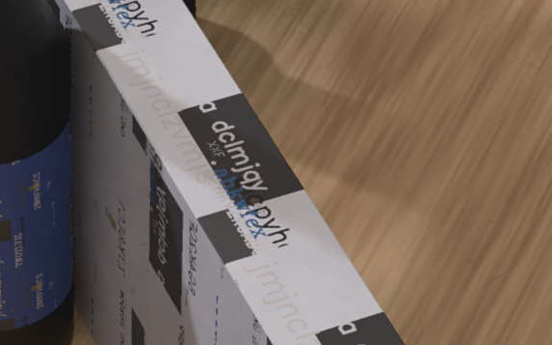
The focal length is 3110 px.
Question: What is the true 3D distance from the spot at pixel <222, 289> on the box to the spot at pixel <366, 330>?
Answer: 7 cm

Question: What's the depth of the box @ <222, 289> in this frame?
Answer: 130 cm

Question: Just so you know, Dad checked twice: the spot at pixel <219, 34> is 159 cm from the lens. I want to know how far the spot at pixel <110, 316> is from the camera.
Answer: 140 cm

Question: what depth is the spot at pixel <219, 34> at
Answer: 159 cm

